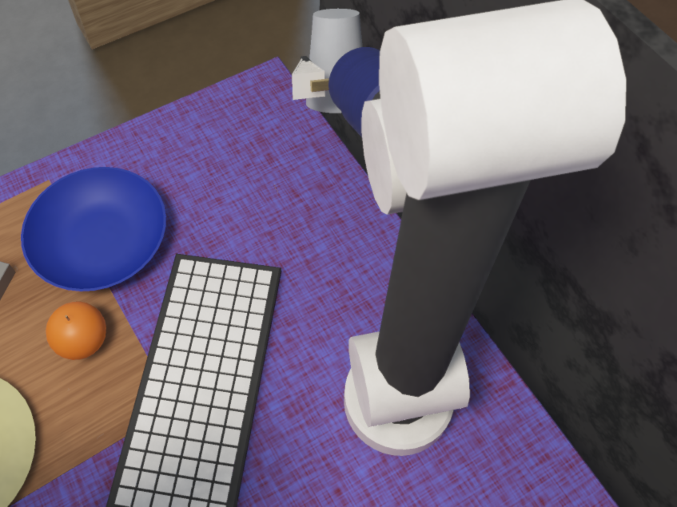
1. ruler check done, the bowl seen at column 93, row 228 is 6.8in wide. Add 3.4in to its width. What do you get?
10.2in
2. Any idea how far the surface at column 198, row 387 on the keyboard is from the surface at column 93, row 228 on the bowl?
~10in
